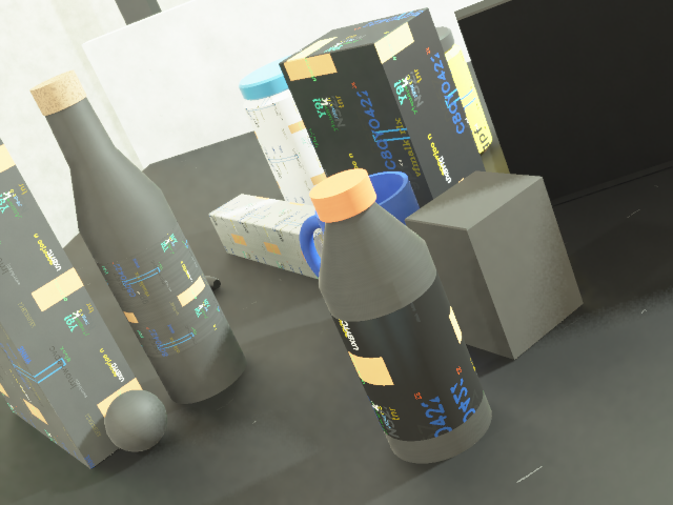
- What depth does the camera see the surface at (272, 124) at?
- 79.8 centimetres
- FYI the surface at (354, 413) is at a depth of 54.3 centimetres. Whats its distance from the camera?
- 54.3 centimetres
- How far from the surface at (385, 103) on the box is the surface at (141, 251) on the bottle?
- 19.9 centimetres
